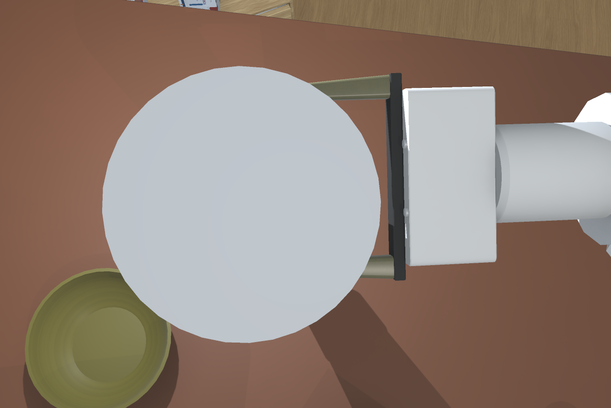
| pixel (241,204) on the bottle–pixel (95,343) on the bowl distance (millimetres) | 463 |
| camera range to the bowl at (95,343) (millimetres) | 588 |
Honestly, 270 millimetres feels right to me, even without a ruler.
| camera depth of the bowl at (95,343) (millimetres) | 588 |
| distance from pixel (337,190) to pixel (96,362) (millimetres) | 471 |
